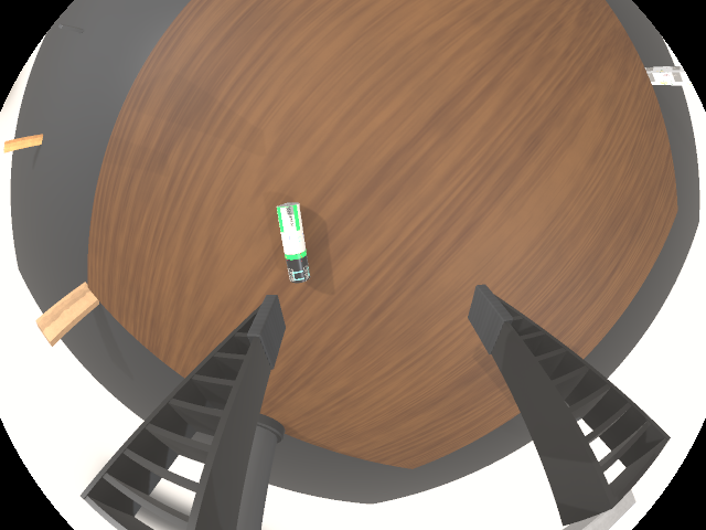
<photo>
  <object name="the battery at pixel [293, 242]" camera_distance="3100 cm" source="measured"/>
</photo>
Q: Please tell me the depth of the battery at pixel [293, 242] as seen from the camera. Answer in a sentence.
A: I think there's been a mix-up: it looks like 18.4 cm, not 3100 cm.
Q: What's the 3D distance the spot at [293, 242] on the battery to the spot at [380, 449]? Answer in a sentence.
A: The distance is about 44 cm.
